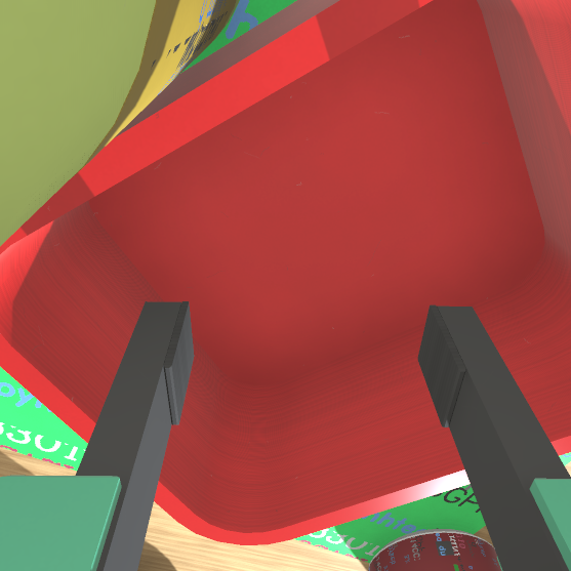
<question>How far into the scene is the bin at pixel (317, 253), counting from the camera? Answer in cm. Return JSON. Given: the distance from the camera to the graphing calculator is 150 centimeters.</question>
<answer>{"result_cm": 19.6}</answer>
